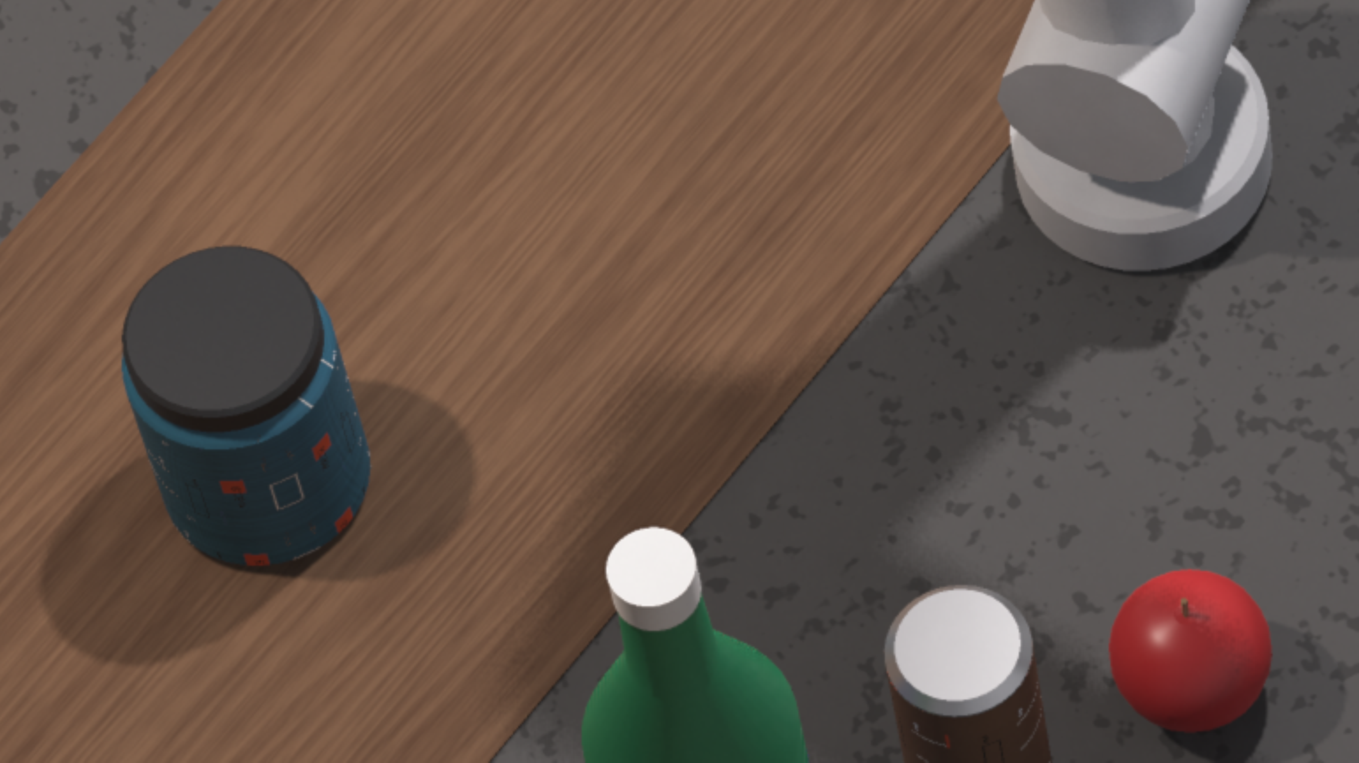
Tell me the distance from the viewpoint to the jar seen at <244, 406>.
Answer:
289 cm.
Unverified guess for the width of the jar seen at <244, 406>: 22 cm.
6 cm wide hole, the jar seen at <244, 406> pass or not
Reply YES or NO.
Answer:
NO.
